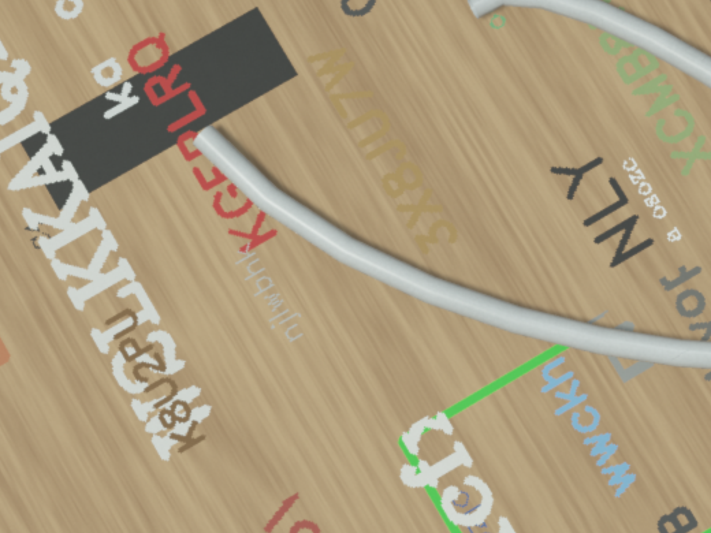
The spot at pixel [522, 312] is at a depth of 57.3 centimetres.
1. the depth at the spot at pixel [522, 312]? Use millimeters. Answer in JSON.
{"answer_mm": 573}
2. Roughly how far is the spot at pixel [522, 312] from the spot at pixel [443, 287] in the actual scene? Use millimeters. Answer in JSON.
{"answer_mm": 18}
